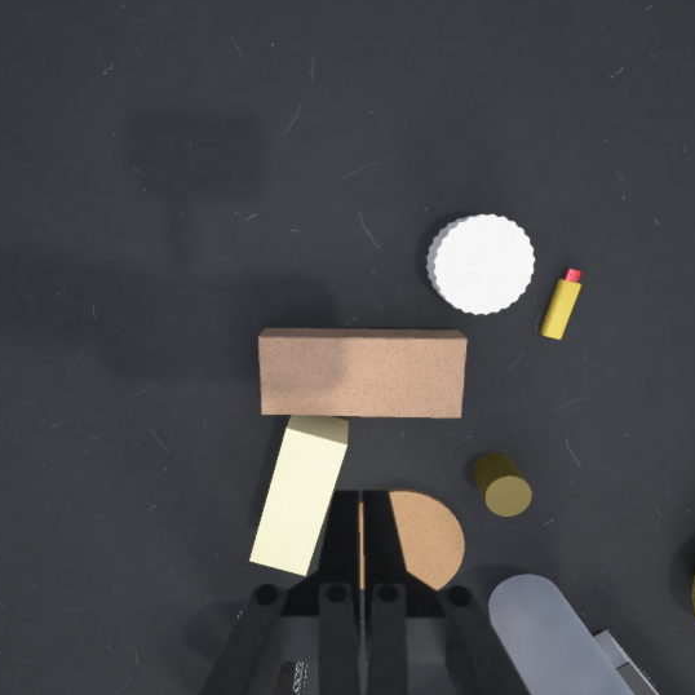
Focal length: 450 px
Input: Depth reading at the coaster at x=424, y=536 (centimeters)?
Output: roughly 32.1 centimetres
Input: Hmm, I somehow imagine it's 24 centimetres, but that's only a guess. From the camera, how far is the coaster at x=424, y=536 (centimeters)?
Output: roughly 32.1 centimetres
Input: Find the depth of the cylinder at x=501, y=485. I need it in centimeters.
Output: roughly 28 centimetres
